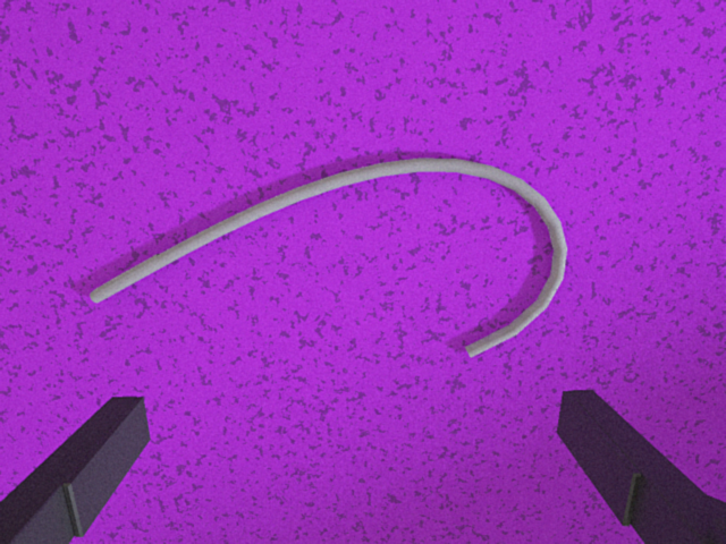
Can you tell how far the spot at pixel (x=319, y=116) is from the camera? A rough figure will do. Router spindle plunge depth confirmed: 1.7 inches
The spot at pixel (x=319, y=116) sits about 8 inches away.
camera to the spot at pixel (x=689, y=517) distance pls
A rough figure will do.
The depth is 3 inches.
